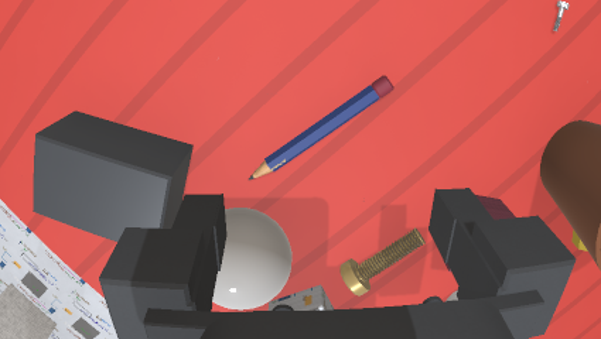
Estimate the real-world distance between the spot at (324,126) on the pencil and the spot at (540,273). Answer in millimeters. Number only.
145
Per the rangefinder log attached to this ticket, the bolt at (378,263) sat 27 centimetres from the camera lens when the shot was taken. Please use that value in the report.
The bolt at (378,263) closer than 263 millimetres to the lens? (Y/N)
N.
